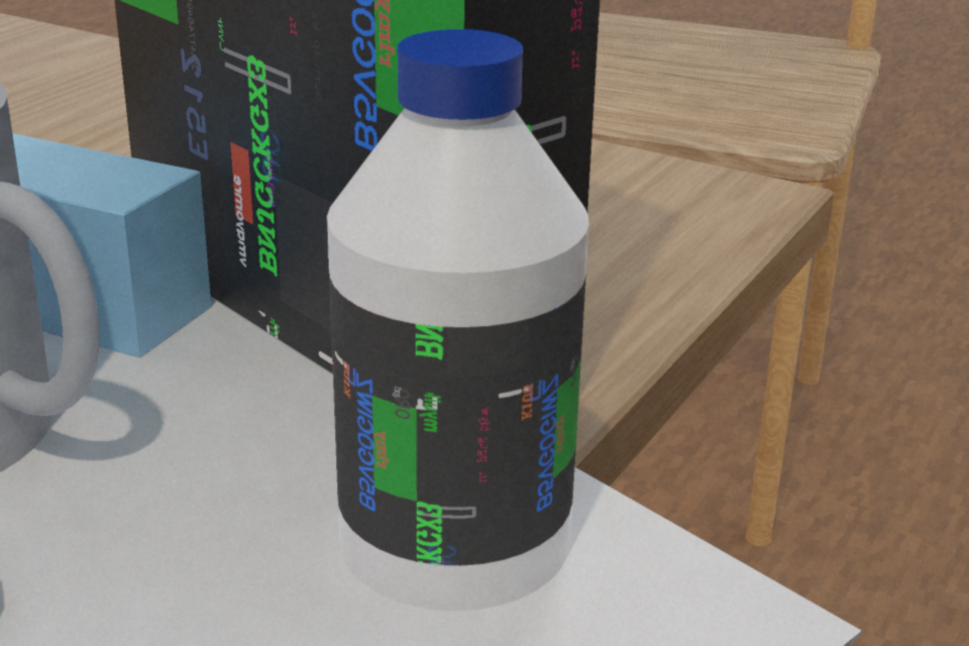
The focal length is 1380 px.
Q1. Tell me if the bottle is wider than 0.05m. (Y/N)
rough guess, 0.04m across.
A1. Y

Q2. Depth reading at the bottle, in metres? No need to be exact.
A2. about 0.33m

